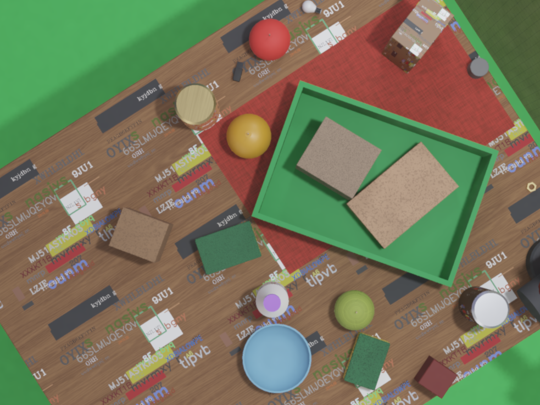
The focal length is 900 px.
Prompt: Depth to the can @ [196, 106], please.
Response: 1.6 meters

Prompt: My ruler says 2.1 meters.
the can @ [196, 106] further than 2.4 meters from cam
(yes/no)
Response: No

